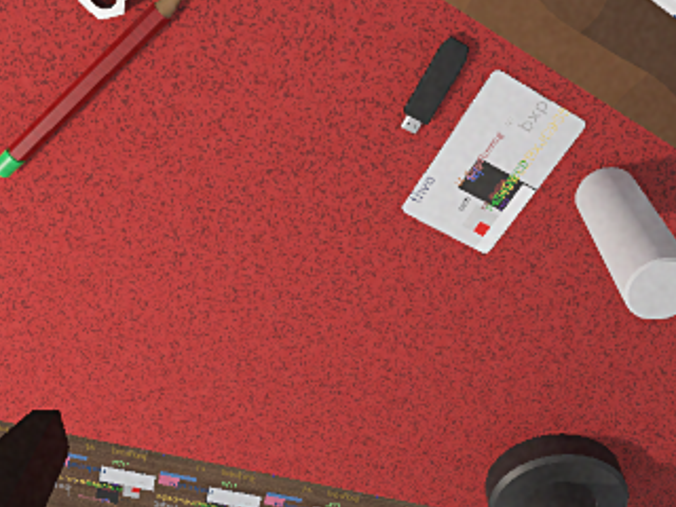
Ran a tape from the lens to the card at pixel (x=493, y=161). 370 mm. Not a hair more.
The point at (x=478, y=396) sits 454 mm from the camera.
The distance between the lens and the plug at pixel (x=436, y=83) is 345 mm.
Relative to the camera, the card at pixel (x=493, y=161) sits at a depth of 370 mm.
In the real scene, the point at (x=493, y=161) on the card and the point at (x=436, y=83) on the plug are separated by 53 mm, point to point.
